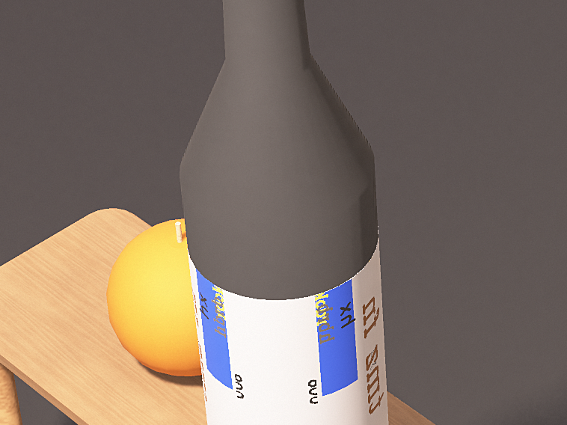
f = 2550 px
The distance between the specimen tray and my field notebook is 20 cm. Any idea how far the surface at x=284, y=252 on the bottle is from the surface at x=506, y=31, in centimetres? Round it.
74 cm.
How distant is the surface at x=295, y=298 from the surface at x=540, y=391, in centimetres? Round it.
46 cm.
